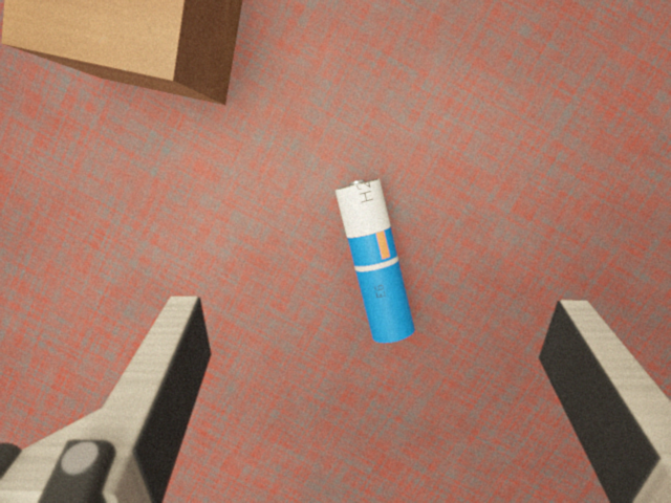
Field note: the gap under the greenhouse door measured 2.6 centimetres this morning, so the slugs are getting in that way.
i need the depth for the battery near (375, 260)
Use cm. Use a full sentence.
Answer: The battery near (375, 260) is at a depth of 17.9 centimetres.
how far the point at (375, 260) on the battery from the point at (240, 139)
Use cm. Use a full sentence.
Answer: Measured point to point, the point at (375, 260) on the battery and the point at (240, 139) are 7.6 centimetres apart.
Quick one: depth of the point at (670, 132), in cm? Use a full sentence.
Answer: The camera sees the point at (670, 132) at a depth of 18.2 centimetres.
